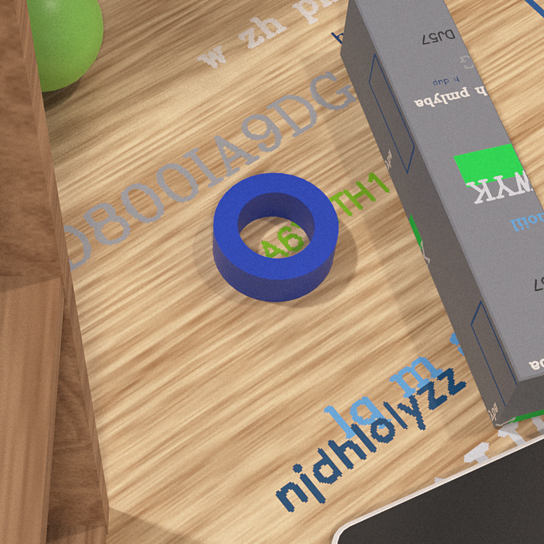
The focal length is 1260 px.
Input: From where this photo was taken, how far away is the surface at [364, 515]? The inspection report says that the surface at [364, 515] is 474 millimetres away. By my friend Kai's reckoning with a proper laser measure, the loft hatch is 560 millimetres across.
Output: 474 millimetres.
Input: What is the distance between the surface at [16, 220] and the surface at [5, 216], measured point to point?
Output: 3 millimetres.
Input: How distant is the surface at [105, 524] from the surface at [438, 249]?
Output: 173 millimetres.
